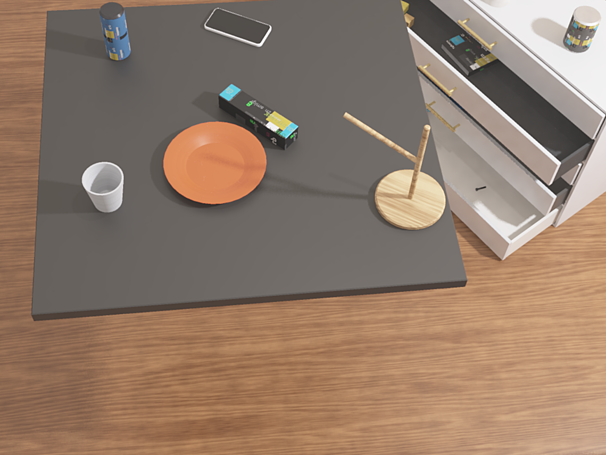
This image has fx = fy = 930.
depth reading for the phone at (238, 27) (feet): 7.1
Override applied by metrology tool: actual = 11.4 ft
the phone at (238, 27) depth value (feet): 11.4
